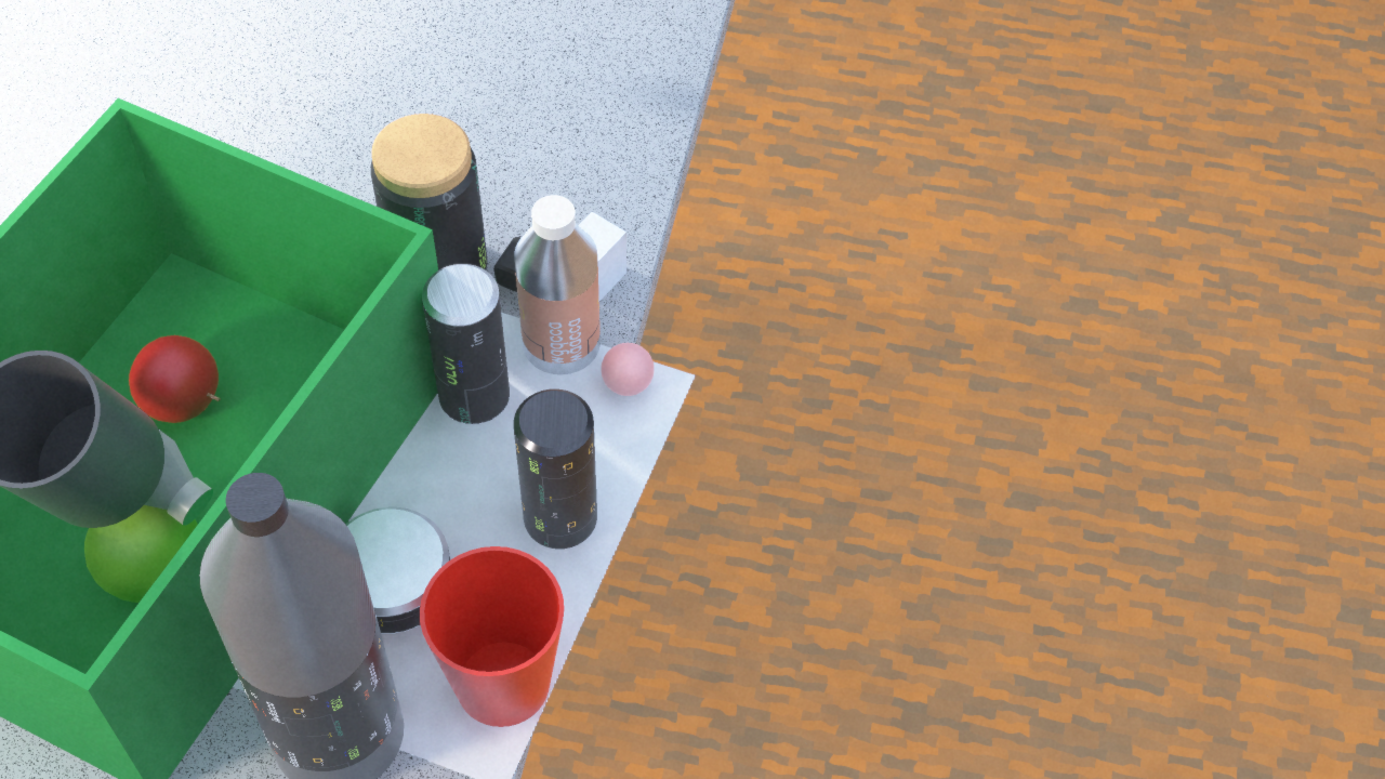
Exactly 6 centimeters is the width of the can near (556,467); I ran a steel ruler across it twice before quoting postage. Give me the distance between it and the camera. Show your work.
Physical size = 6.0 cm (as stated)
Opposite edges: (518, 472), (594, 465)
Size in the image = √((594 - 518)² + (472 - 465)²) = 76 px
Focal length ≈ 1790 px
Depth = focal length · physical size / size in the image = 1790 · 6.0 / 76 = 141.3 cm
